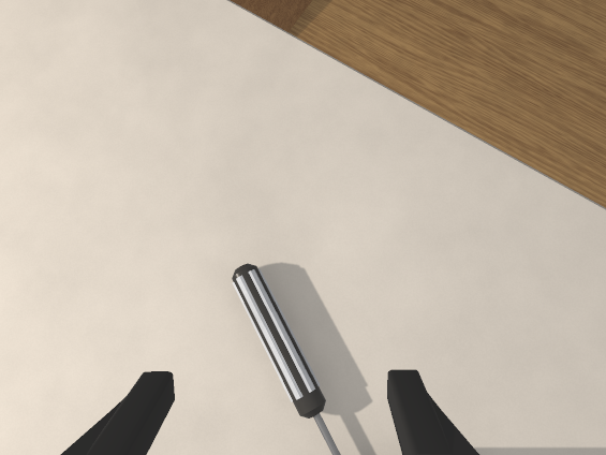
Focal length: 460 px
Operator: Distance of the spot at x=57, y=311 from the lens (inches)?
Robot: 9.6 inches
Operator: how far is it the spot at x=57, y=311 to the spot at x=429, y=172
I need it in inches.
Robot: 8.2 inches
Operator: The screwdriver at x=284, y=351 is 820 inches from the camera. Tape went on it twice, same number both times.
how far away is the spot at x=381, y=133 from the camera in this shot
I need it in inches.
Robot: 9.8 inches
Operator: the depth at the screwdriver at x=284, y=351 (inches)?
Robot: About 8.4 inches, going by the photo. Is 820 inches a typo?
